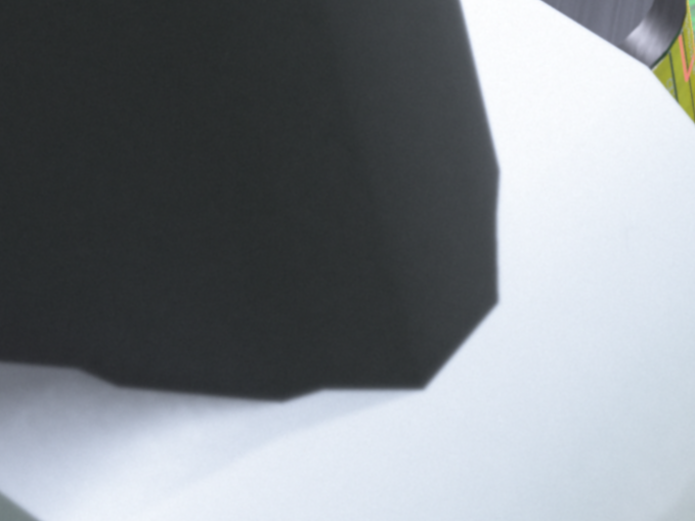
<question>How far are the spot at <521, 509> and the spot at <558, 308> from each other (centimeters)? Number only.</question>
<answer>2.2</answer>
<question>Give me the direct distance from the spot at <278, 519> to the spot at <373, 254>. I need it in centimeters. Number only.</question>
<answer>2.6</answer>
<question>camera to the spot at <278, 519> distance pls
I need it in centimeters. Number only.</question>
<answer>25.2</answer>
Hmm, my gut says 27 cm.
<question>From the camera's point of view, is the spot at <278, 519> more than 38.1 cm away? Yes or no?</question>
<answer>no</answer>
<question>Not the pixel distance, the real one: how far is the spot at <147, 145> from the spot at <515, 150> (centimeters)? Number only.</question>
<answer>5.5</answer>
